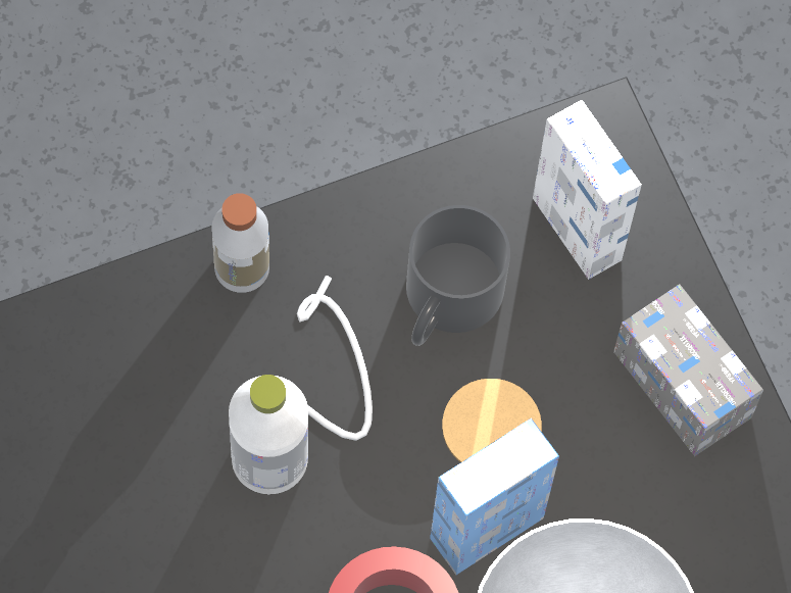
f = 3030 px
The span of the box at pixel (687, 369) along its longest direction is 0.13 meters.
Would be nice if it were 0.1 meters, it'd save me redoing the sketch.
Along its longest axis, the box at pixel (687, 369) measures 0.13 meters.
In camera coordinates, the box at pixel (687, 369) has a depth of 2.62 meters.
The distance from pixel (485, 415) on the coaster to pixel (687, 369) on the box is 0.19 meters.
